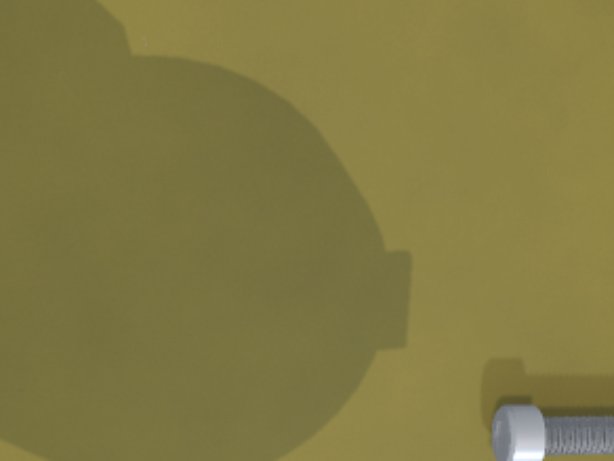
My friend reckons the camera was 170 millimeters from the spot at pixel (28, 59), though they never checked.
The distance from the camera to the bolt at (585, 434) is 268 millimeters.
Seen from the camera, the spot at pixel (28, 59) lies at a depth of 228 millimeters.
